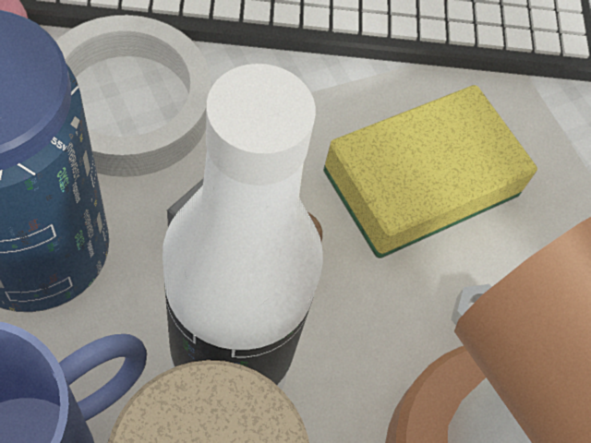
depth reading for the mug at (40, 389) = 38.8 cm
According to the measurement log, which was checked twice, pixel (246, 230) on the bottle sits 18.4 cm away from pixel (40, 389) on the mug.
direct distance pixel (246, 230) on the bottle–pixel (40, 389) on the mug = 18.4 cm
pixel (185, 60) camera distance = 48.8 cm
